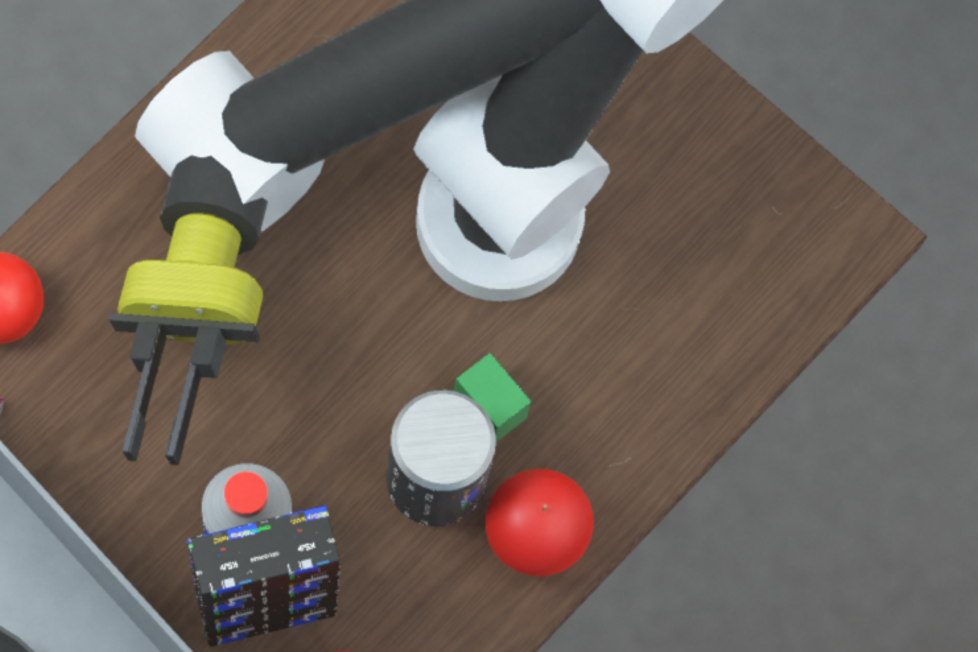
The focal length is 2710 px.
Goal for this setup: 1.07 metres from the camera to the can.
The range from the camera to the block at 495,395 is 1.99 metres.
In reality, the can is 0.07 metres wide.
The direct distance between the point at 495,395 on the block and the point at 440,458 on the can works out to 0.1 metres.
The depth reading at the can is 1.91 metres.
